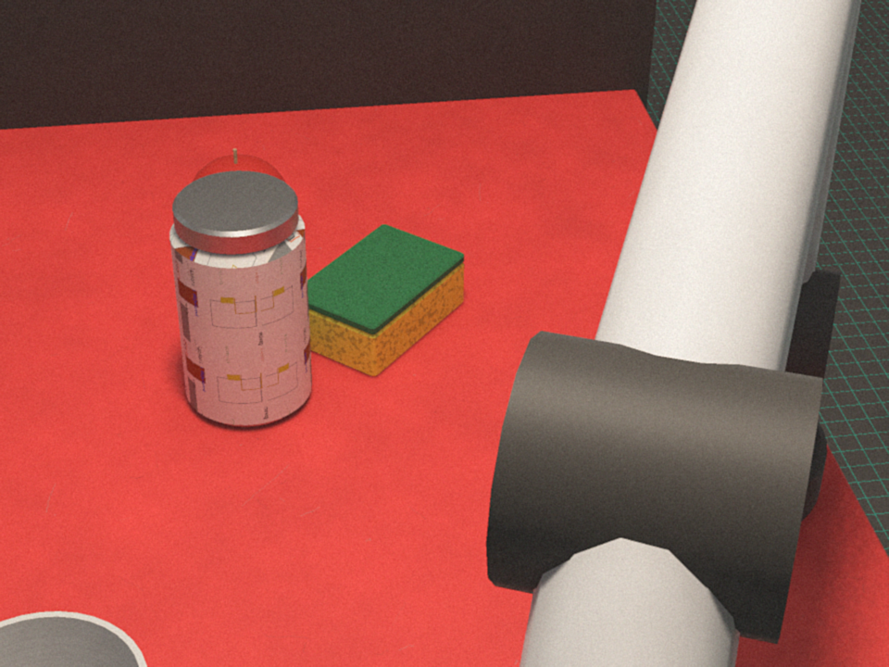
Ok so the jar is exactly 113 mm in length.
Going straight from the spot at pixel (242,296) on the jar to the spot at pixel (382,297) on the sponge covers 97 mm.
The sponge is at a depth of 754 mm.
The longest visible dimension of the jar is 113 mm.
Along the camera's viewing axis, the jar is 676 mm out.
